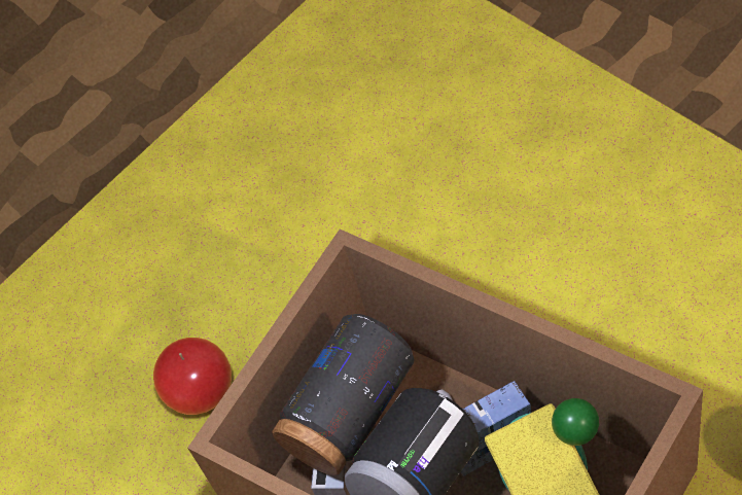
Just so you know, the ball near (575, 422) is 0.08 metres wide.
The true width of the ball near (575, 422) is 0.08 metres.
